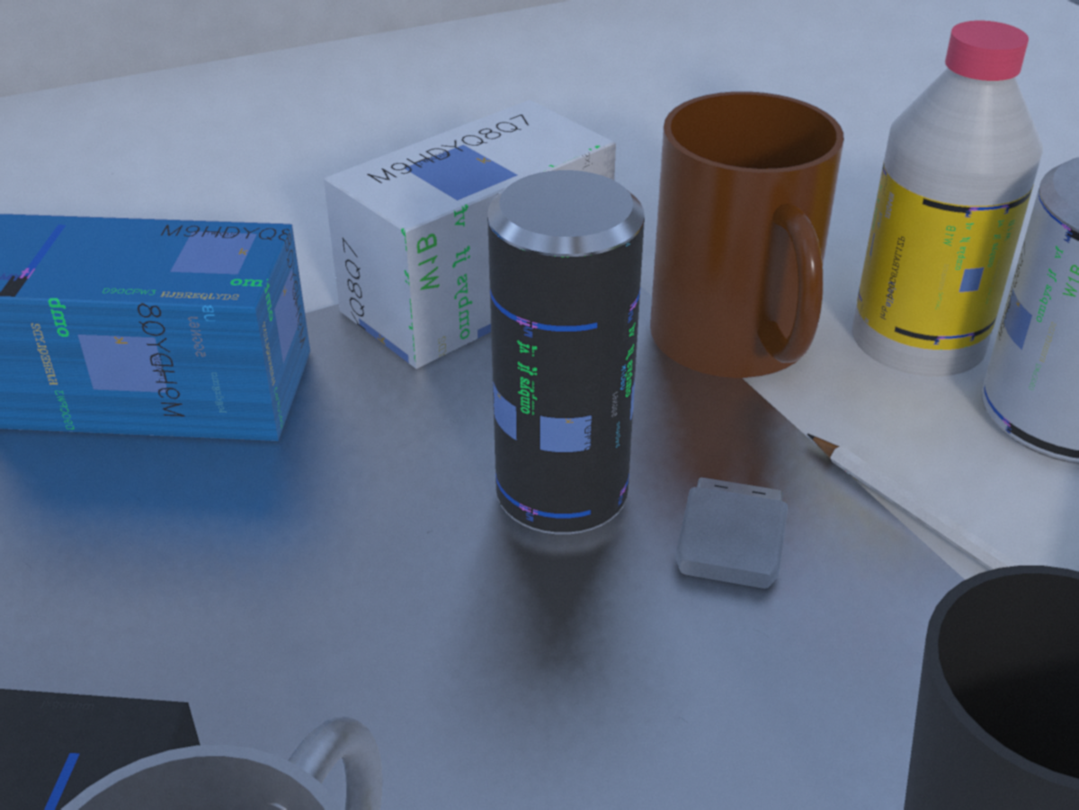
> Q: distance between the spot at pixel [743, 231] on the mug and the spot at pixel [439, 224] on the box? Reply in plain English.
Straight-line distance, the spot at pixel [743, 231] on the mug to the spot at pixel [439, 224] on the box: 12.9 centimetres.
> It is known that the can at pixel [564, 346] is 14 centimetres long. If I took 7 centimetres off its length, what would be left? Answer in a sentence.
That would be 7 centimetres.
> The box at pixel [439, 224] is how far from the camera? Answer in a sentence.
The distance from the camera to the box at pixel [439, 224] is 53.7 centimetres.
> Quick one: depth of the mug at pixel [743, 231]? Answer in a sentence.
Measured from the camera, the mug at pixel [743, 231] is 52 centimetres away.
